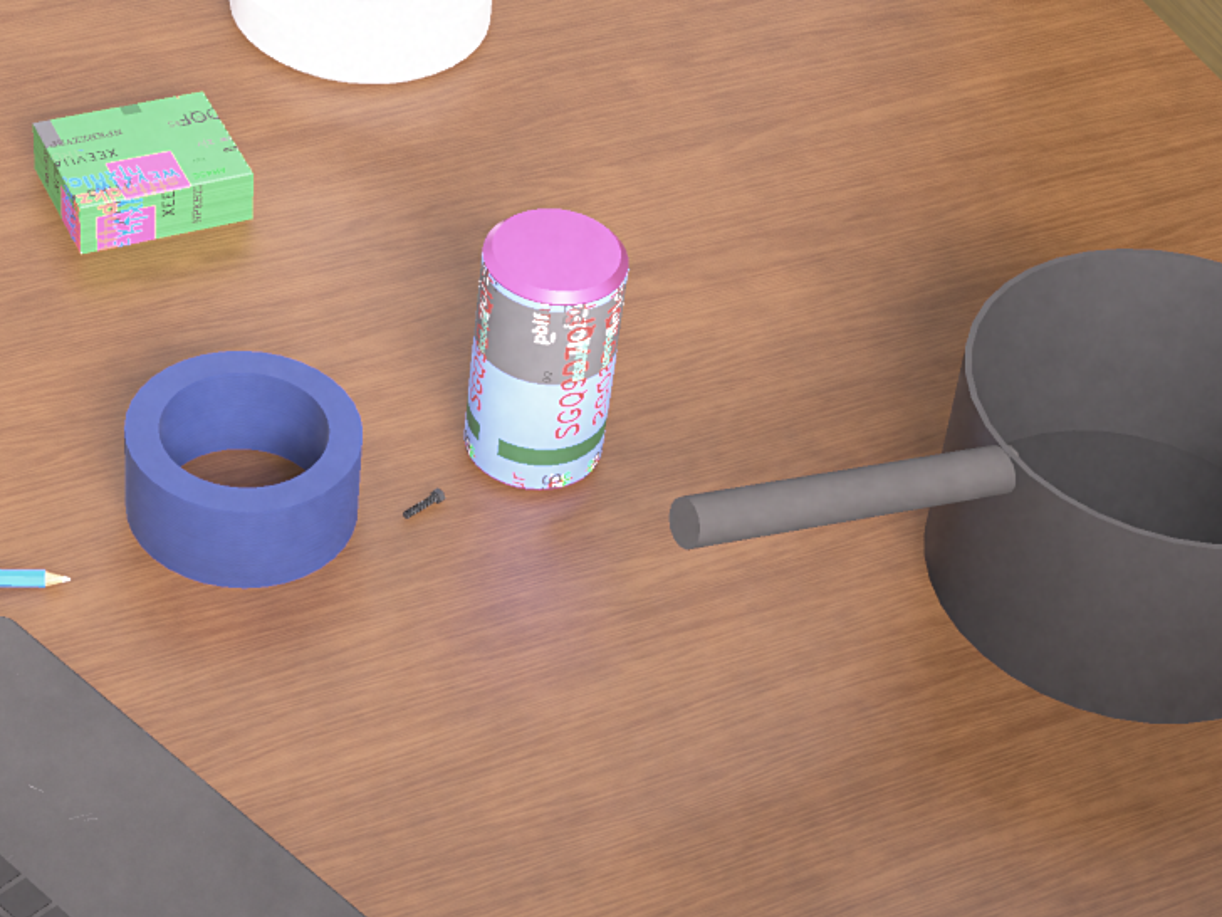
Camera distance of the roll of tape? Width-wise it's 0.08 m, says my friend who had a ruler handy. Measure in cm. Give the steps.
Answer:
True span = 8.0 cm, as given
Endpoints: (125, 469), (360, 469)
Span in the image = 360 - 125 = 235 px
Focal length: about 2920 px
Depth = focal length * true span / span in the image = 2920 * 8.0 / 235 = 99.4 cm
